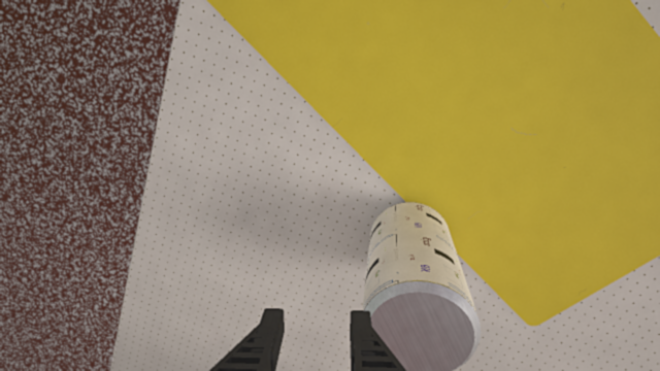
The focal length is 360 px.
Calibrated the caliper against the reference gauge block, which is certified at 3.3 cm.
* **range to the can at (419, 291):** 19.3 cm
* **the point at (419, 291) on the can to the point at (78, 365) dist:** 216.1 cm
